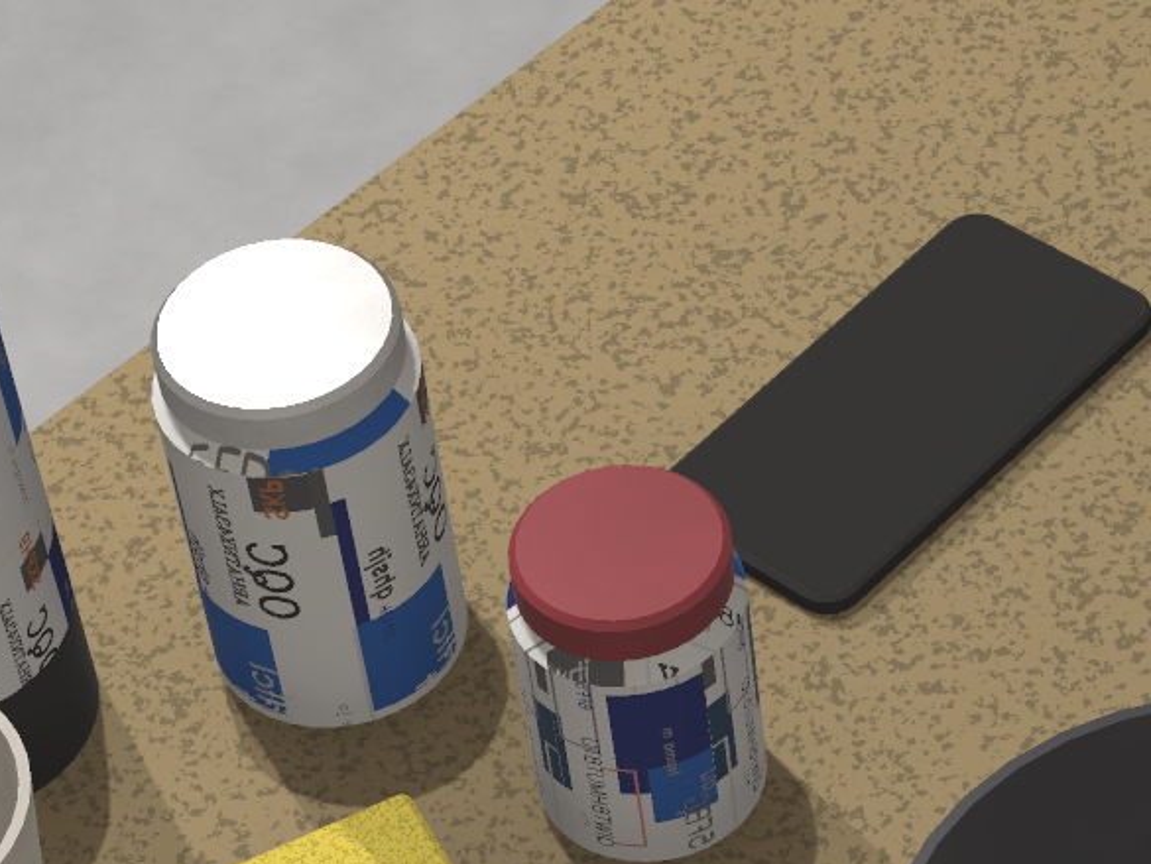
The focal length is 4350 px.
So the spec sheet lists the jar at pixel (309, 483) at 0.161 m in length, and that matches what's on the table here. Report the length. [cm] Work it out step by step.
Physical size = 16.1 cm (from the question)
There's nothing to calculate: the length is 16.1 cm.
